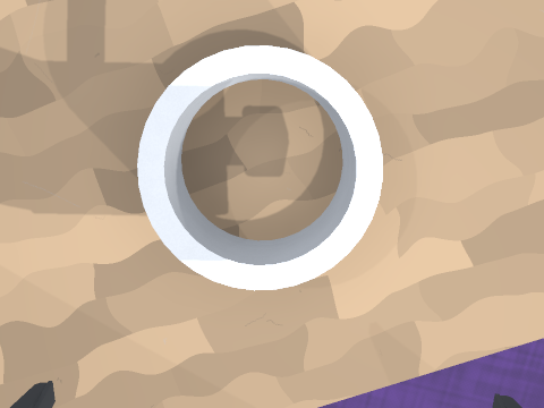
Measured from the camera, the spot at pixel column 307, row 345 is 30.8 cm away.
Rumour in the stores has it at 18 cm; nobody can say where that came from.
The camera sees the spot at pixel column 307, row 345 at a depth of 30.8 cm.
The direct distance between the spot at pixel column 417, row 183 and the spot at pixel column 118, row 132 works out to 14.3 cm.
